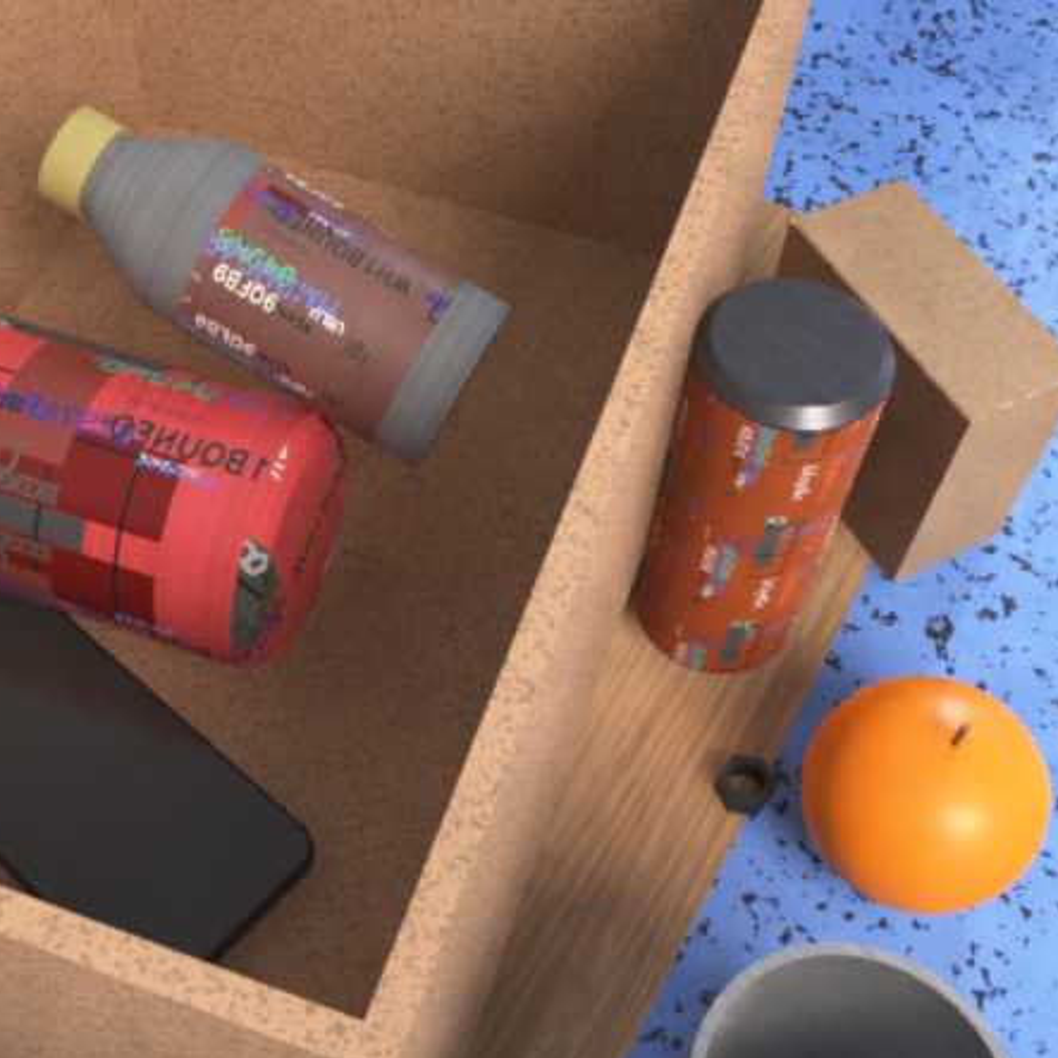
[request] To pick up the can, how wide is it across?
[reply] 5 cm
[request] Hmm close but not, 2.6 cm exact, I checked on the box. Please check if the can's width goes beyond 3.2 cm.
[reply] No
